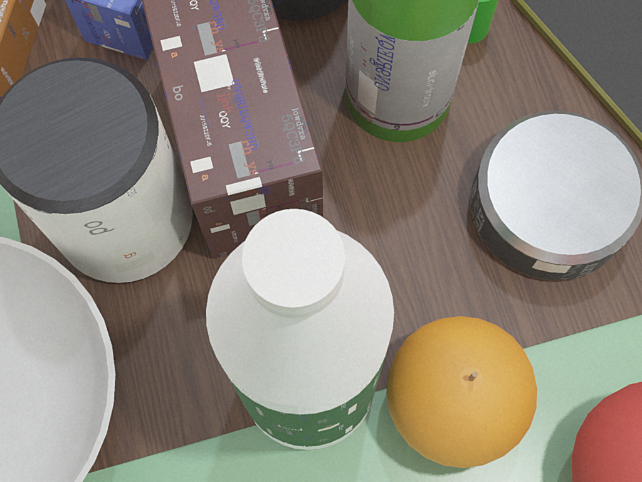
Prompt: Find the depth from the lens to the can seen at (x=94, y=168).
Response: 371 mm

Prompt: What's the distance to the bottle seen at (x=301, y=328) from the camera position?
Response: 277 mm

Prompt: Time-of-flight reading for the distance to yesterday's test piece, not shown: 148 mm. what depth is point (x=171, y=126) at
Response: 499 mm

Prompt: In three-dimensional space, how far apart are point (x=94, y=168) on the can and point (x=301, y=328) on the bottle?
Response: 141 mm

